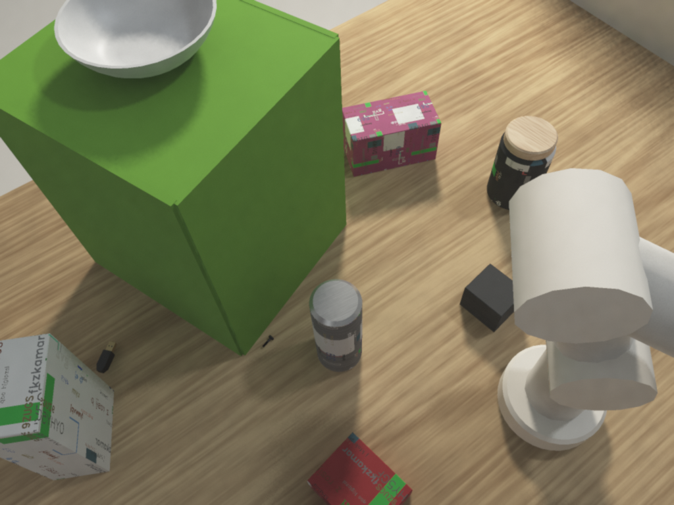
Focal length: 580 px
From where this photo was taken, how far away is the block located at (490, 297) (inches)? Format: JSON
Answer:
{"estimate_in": 26.5}
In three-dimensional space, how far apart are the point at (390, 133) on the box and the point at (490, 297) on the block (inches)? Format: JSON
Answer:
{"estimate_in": 10}
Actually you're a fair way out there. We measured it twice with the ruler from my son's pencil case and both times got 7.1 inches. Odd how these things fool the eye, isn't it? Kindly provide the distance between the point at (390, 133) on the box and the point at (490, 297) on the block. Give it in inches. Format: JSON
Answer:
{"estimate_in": 7.1}
